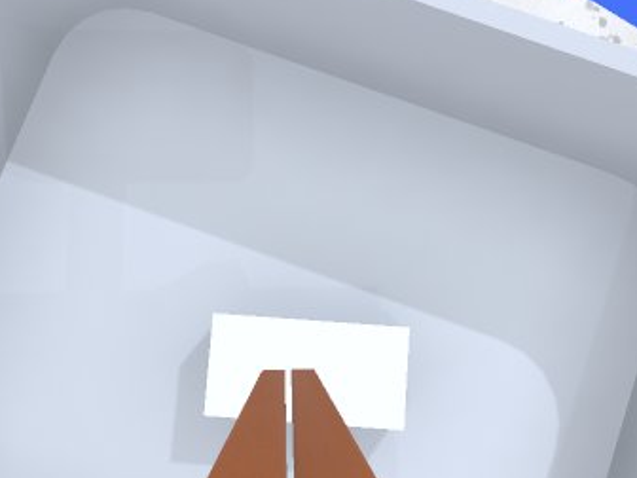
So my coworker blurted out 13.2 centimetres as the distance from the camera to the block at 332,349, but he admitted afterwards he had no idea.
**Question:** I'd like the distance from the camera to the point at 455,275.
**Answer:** 23.8 centimetres

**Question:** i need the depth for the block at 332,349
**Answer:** 21.4 centimetres

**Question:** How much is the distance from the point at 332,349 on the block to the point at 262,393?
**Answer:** 9.4 centimetres

